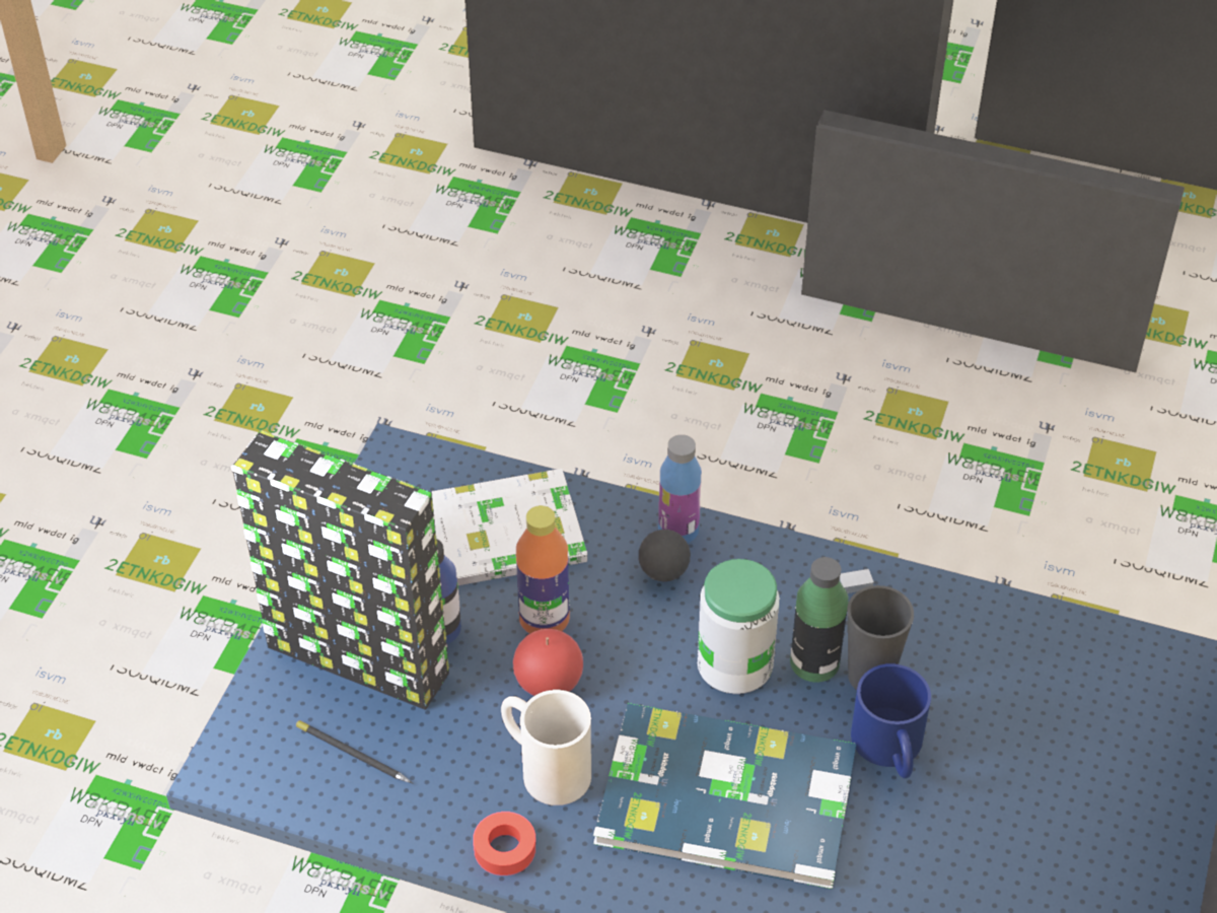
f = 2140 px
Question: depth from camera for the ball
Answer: about 2.29 m

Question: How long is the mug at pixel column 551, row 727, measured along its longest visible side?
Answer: about 0.11 m

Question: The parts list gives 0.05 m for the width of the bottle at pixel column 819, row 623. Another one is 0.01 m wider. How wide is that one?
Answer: 0.06 m

